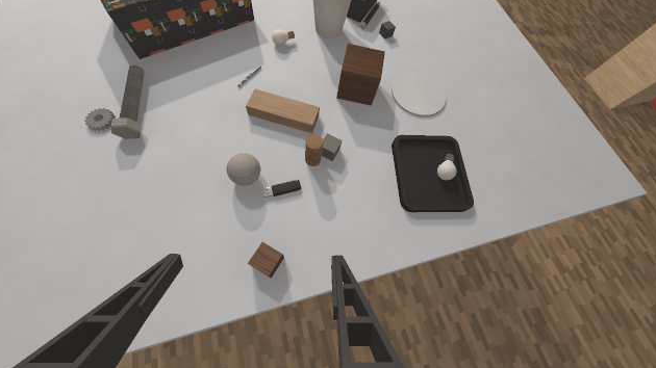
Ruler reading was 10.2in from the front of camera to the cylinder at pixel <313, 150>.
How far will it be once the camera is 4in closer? Going by the figure you gave, it's 6.2in.
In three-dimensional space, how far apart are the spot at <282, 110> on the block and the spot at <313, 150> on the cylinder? It comes to 2.9in.
